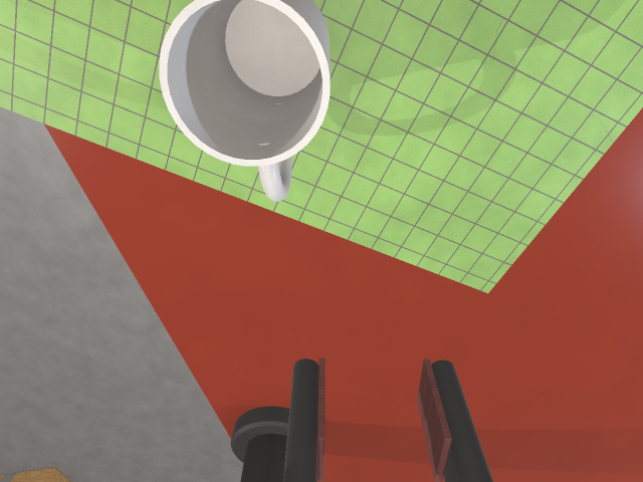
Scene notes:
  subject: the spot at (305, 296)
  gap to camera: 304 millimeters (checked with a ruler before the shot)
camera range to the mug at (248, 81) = 223 millimeters
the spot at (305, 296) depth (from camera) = 304 millimeters
